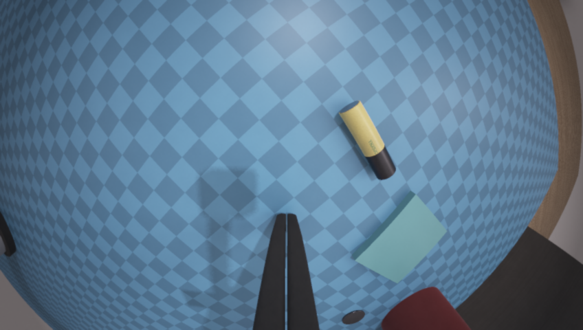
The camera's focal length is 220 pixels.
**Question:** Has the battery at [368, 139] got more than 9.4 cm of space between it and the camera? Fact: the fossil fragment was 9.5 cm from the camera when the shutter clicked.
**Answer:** Yes

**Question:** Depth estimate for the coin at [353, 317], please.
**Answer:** 18.4 cm

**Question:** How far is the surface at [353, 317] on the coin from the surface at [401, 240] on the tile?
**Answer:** 10.7 cm

